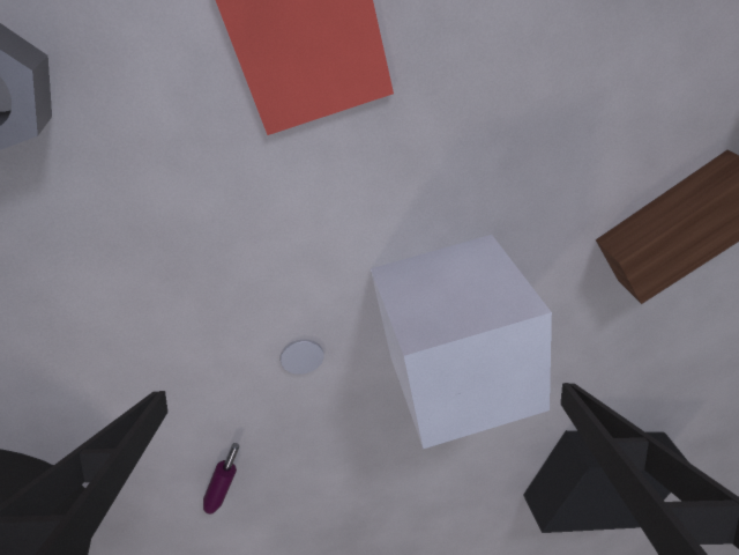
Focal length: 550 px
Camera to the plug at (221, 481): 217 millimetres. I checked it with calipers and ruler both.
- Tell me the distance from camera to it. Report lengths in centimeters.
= 21.7
